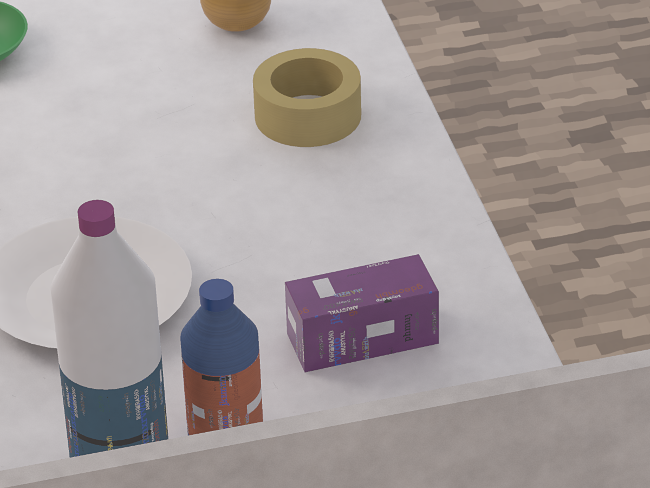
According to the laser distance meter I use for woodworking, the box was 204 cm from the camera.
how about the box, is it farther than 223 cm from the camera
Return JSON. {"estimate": false}
